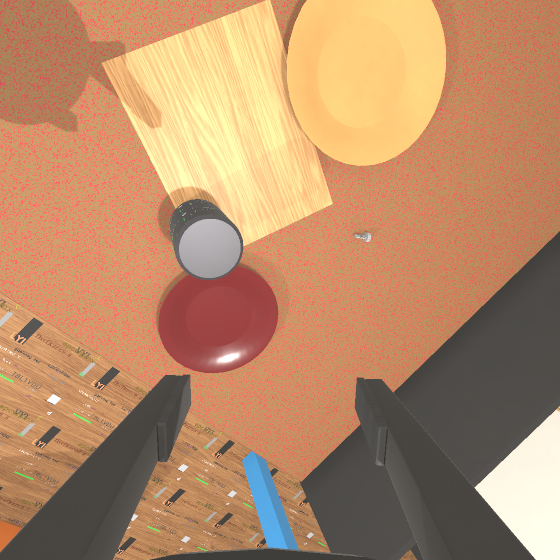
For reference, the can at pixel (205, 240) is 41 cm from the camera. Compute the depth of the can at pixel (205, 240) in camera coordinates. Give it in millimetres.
That's 410 millimeters.
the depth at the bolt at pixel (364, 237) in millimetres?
The depth is 591 millimeters.
